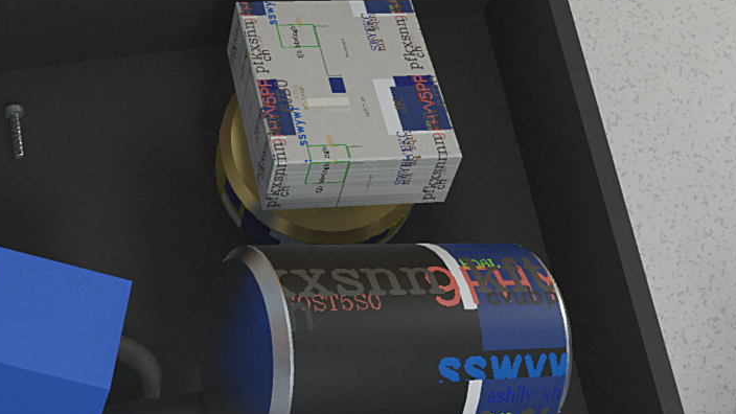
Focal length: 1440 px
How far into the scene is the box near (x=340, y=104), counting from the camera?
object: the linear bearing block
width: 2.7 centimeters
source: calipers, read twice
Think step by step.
Actual size ≈ 7.6 cm
Opposite edges: (239, 106), (442, 97)
Apparent size = √((442 - 239)² + (106 - 97)²) = 203 px
Depth = focal length × actual size / apparent size = 1440 × 7.6 / 203 = 53.9 cm
